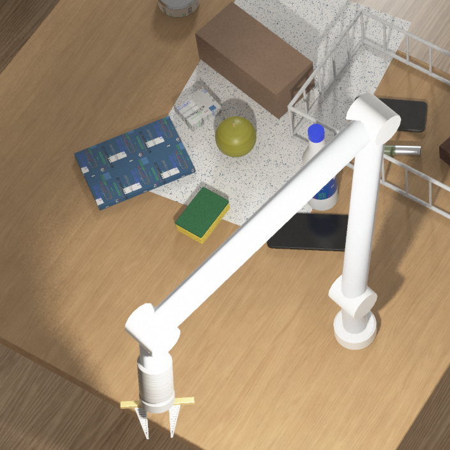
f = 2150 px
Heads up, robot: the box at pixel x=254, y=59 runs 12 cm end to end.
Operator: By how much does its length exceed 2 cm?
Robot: 10 cm
